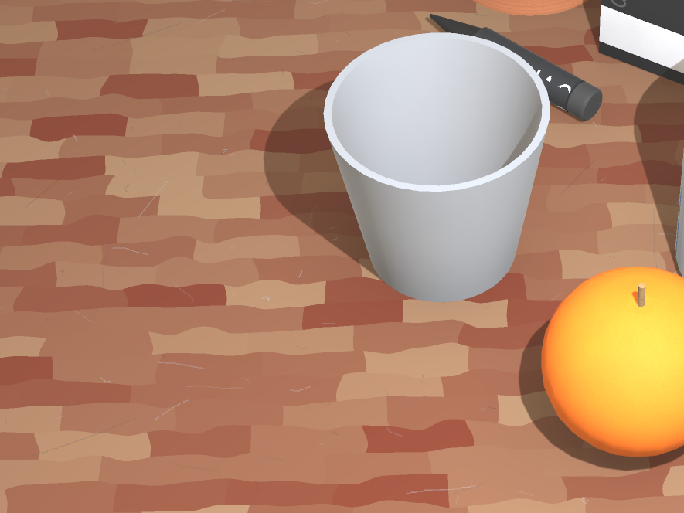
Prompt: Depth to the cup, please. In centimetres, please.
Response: Approx. 82.6 centimeters

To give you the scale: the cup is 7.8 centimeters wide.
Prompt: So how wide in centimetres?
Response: 7.8 centimeters

